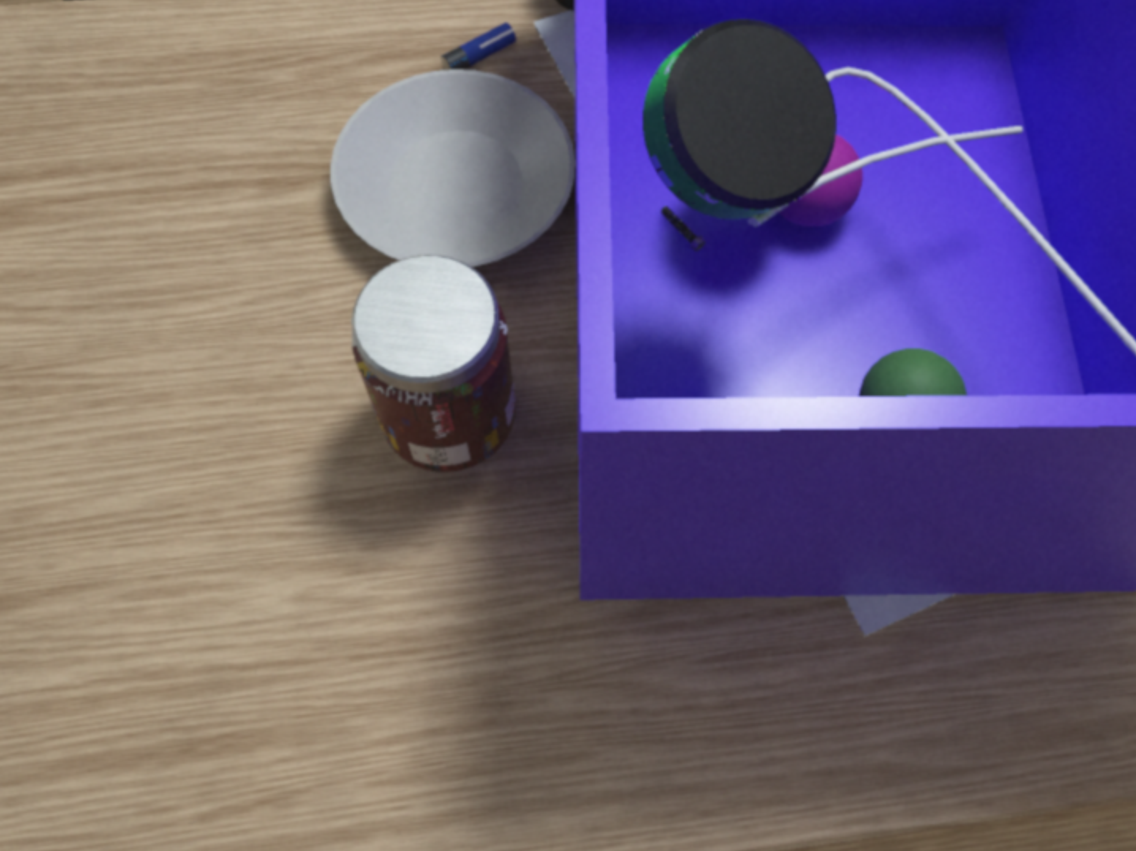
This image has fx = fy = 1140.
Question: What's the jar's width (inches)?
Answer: 2.8 in.

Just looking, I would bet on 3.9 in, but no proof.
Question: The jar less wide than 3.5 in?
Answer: Yes.

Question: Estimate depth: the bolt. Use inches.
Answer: 26.9 in.

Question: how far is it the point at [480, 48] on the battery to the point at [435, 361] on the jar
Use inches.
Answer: 11.6 in.

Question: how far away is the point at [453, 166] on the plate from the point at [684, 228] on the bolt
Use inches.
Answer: 5.9 in.

